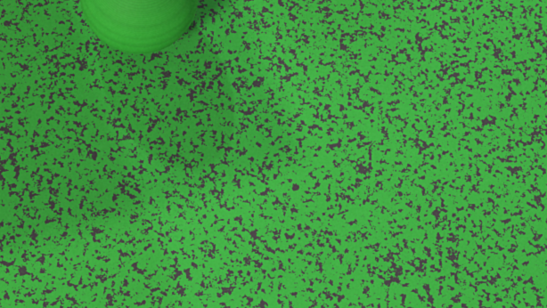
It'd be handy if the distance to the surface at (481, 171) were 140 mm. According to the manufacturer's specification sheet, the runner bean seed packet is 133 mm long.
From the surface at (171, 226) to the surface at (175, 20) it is 68 mm.
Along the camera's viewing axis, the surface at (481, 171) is 602 mm out.
